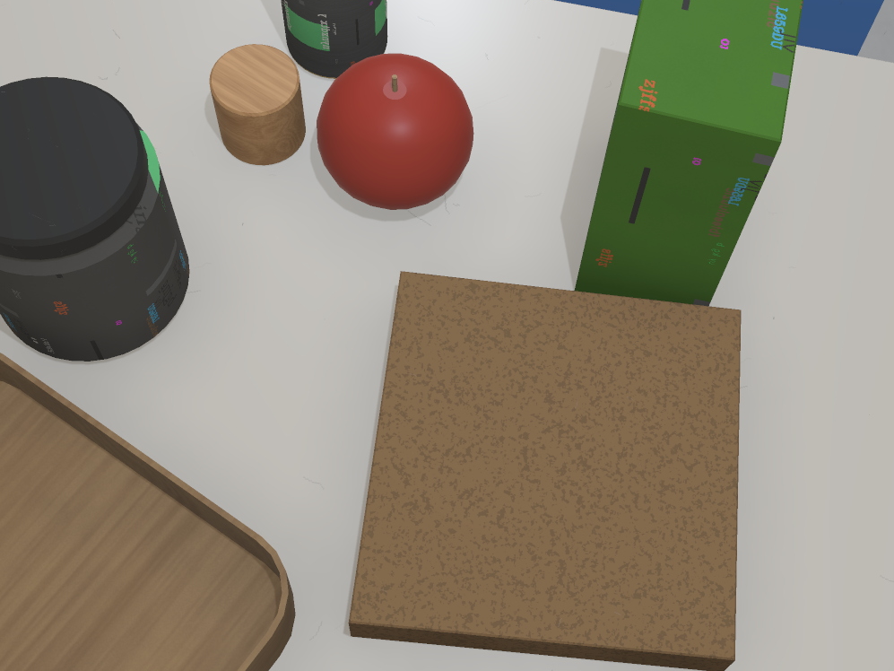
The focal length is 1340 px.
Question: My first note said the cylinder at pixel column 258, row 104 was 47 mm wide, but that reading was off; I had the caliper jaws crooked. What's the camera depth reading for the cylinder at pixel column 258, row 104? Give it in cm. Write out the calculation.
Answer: Actual size ~ 4.1 cm
Opposite edges: (215, 110), (301, 98)
Size in pixels = sqrt((301 - 215)**2 + (110 - 98)**2) = 87 px
Distance = focal length * actual size / size in pixels = 1340 * 4.1 / 87 = 63.1 cm
